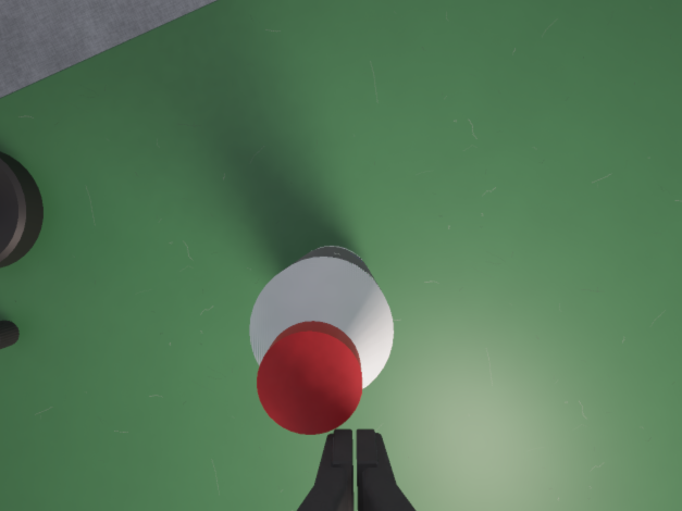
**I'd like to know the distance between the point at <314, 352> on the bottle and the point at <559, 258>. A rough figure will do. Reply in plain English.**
Straight-line distance, the point at <314, 352> on the bottle to the point at <559, 258>: 26 centimeters.

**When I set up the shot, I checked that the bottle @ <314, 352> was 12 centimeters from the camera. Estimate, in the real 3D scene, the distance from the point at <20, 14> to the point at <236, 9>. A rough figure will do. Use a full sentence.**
The 3D distance between the point at <20, 14> and the point at <236, 9> comes to 93 centimeters.

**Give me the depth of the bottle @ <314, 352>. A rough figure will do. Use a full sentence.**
The distance from the camera to the bottle @ <314, 352> is 12 centimeters.

